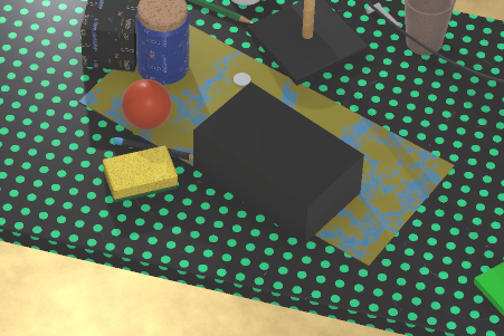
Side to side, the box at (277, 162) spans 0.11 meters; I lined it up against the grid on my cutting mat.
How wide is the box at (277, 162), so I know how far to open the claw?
0.11 meters

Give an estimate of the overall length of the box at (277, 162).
About 0.17 meters

